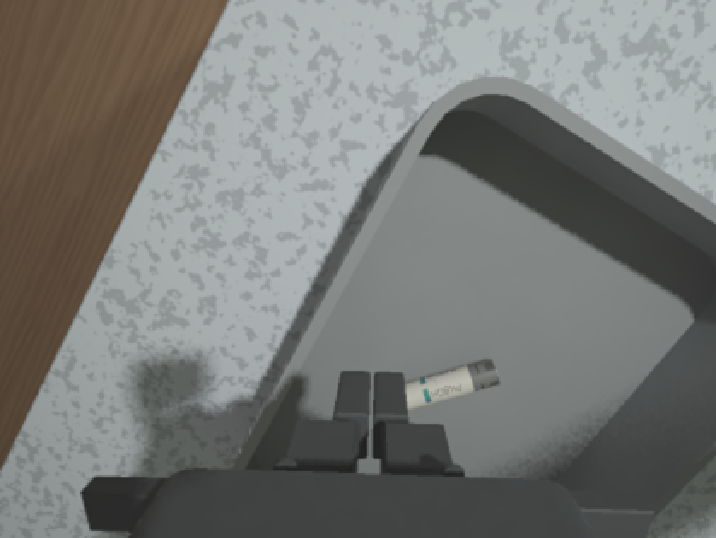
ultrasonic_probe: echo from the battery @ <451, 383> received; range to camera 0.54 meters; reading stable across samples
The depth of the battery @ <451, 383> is 0.54 meters.
